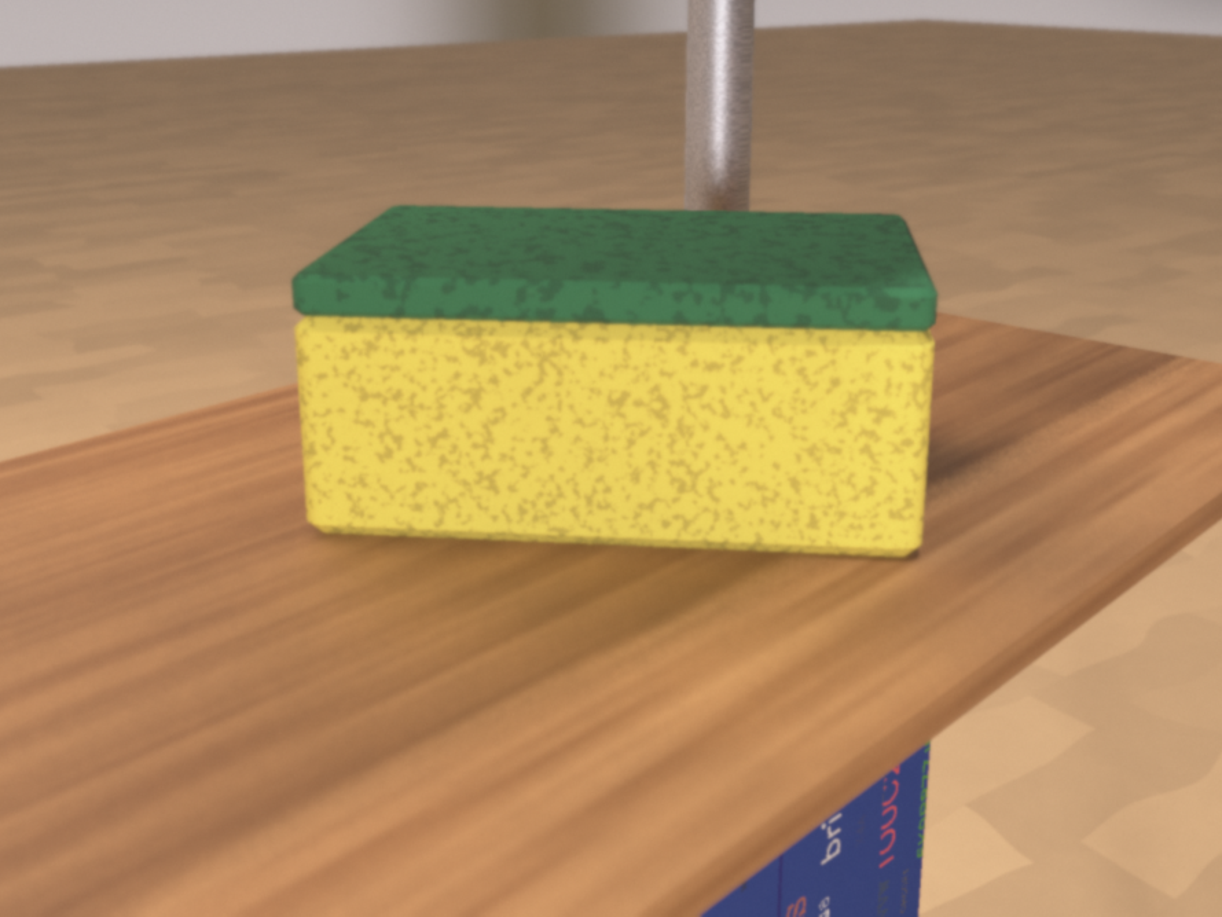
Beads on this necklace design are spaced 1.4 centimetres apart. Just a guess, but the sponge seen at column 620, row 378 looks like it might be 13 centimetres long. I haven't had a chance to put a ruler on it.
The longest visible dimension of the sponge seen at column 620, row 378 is 9 centimetres.
